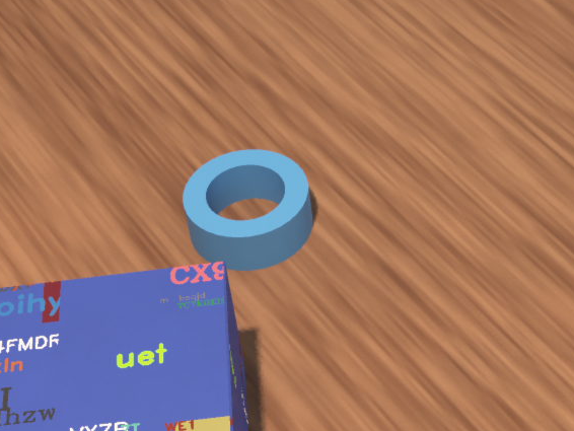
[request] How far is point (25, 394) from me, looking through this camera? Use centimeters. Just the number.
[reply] 55.1
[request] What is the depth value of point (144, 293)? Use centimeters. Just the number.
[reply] 57.8
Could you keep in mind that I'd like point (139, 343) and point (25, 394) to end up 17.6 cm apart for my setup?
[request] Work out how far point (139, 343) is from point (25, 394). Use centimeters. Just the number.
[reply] 4.1
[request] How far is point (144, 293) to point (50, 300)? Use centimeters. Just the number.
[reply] 3.3
